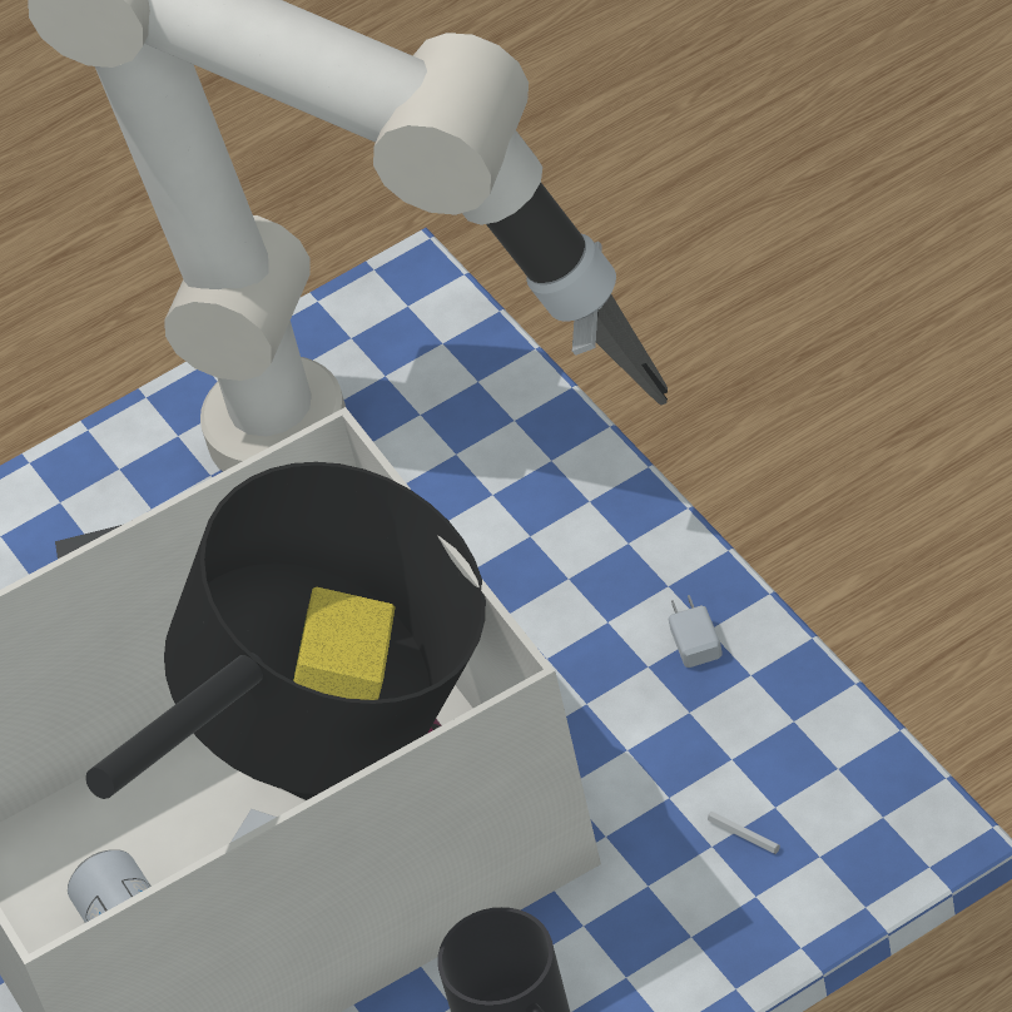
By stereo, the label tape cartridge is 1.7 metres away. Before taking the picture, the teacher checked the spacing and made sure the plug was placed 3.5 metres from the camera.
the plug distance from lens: 3.5 metres.
